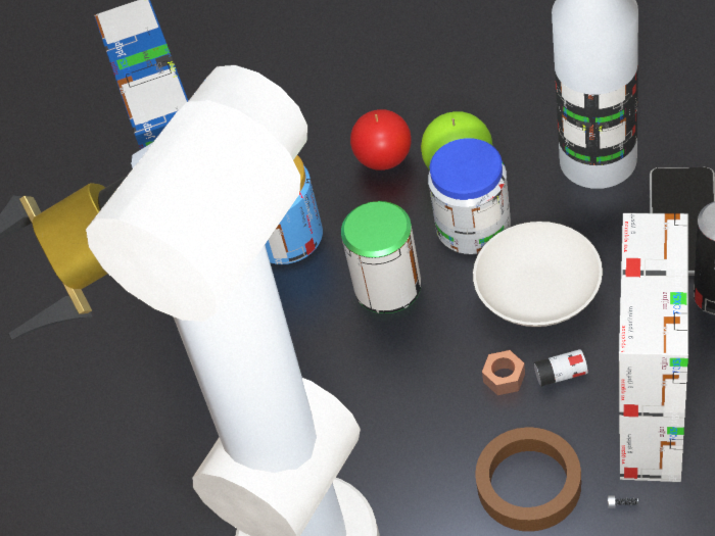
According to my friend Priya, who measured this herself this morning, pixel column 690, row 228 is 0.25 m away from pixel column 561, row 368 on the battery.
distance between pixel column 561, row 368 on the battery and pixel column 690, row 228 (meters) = 0.25
